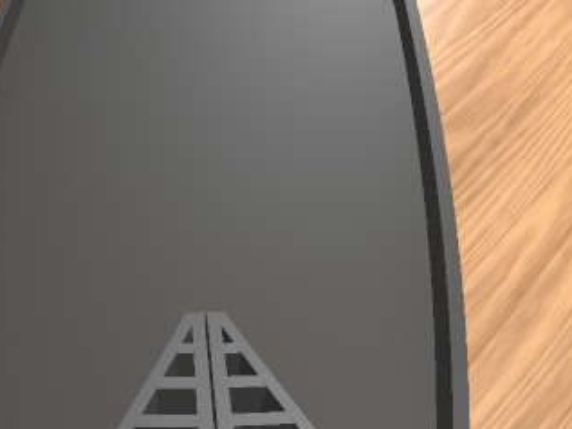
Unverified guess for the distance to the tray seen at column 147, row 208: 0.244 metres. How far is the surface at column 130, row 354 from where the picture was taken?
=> approx. 0.151 metres
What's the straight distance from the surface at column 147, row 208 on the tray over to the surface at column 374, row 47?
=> approx. 0.102 metres
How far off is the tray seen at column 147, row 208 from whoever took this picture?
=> approx. 0.171 metres
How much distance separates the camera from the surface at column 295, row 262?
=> approx. 0.171 metres
